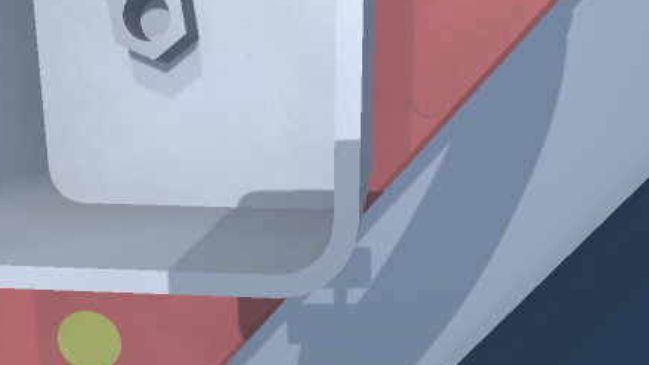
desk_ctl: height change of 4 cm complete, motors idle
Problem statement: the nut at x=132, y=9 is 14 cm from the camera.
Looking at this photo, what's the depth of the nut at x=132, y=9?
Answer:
14 cm.
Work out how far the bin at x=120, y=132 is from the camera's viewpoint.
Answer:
Roughly 15 cm.
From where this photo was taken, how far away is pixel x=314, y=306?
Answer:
Roughly 78 cm.
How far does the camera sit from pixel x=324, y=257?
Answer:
Roughly 9 cm.
